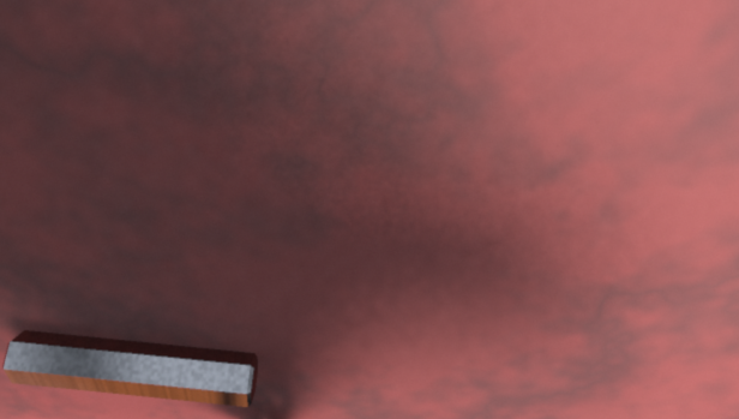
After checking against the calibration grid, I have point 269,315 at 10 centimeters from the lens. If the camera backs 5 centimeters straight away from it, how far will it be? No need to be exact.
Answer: Going by the figure you gave, it's 15 centimeters.
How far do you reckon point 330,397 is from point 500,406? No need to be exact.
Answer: Straight line: 3 centimeters.
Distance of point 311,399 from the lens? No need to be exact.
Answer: 12 centimeters.
